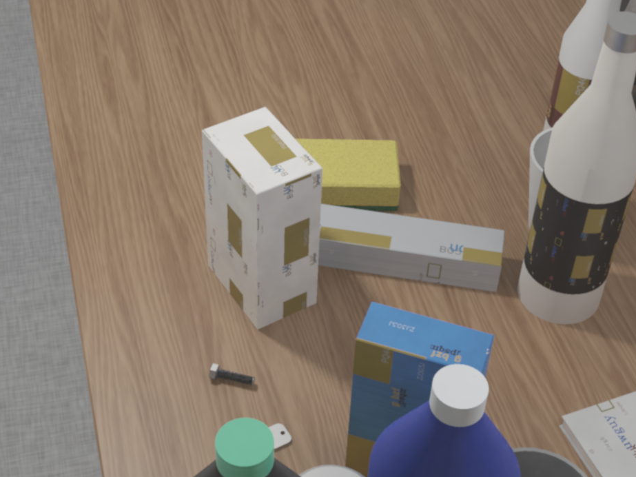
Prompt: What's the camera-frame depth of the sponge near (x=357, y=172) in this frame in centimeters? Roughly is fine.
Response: 118

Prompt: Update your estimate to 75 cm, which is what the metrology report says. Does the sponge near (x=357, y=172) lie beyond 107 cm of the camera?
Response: no

